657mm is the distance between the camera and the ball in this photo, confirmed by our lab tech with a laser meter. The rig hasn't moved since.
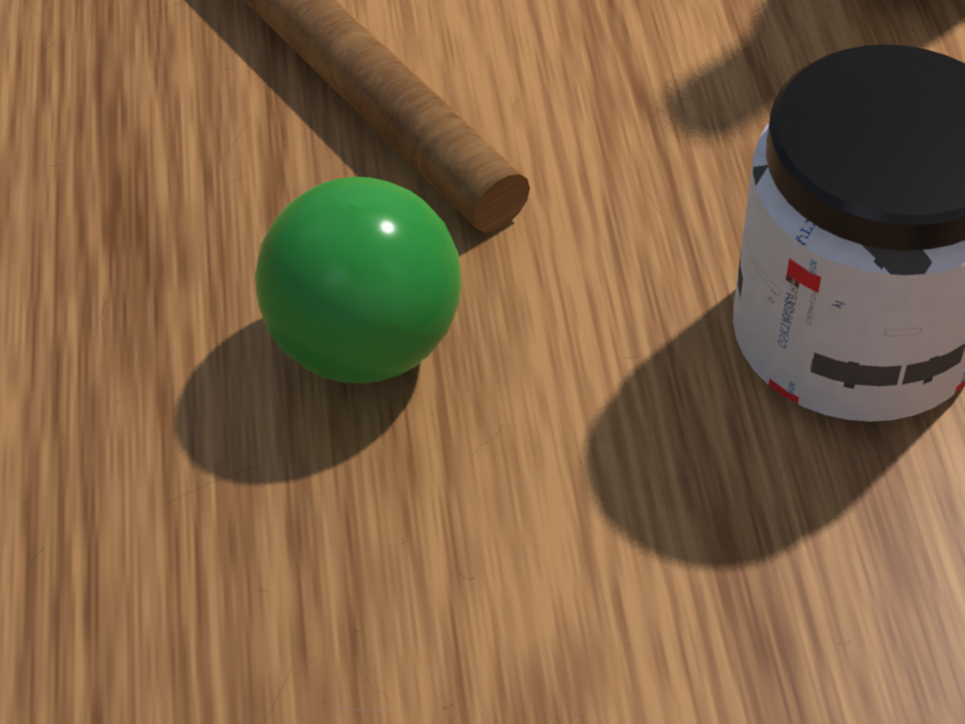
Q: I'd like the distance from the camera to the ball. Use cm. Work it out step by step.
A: Distance ≈ 65.7 cm, as given
So the depth is 65.7 cm.
